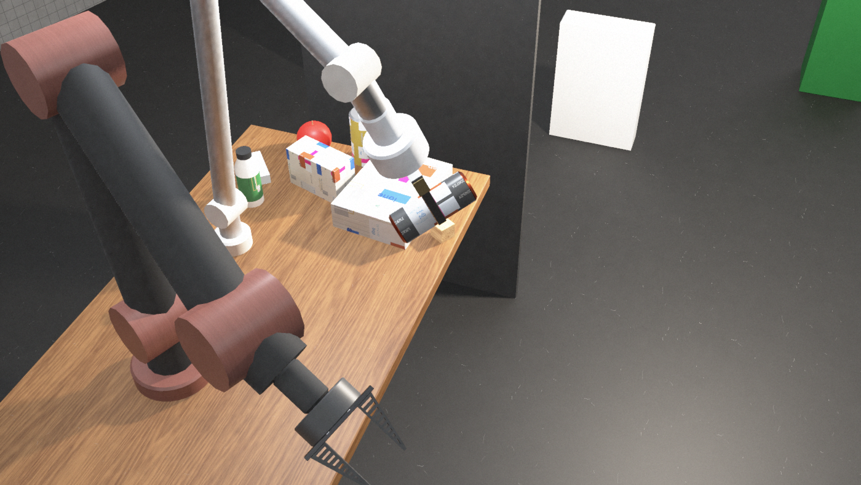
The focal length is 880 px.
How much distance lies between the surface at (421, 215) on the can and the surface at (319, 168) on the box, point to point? 47 cm
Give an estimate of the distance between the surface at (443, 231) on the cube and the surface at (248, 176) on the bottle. 40 cm
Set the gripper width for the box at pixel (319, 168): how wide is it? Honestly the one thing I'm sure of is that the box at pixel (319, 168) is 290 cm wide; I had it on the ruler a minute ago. I think there's been a mix-up: it looks like 14 cm, not 290 cm.
